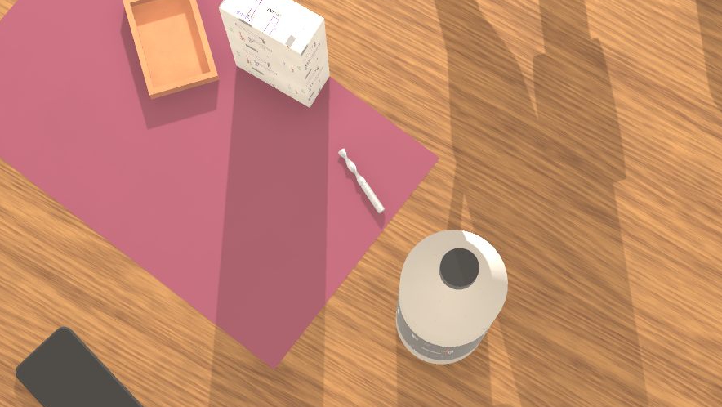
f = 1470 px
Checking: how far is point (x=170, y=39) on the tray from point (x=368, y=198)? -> 258 millimetres.
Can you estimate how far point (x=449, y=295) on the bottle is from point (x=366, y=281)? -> 293 millimetres.
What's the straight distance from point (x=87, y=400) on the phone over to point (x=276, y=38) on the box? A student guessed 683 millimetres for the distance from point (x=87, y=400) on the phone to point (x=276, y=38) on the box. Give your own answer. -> 396 millimetres.
